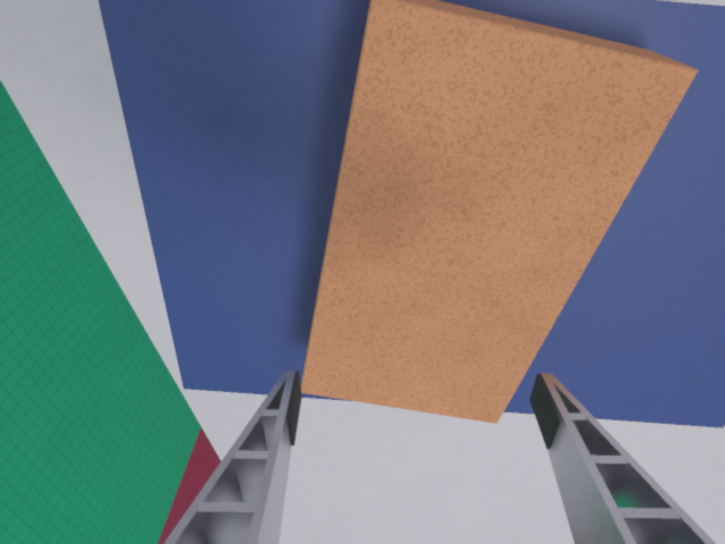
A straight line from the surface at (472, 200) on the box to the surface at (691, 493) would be 36.9 cm long.
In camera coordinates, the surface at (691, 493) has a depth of 39.9 cm.
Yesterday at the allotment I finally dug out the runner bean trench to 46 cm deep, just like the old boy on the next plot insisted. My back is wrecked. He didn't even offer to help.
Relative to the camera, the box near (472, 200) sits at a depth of 20.7 cm.
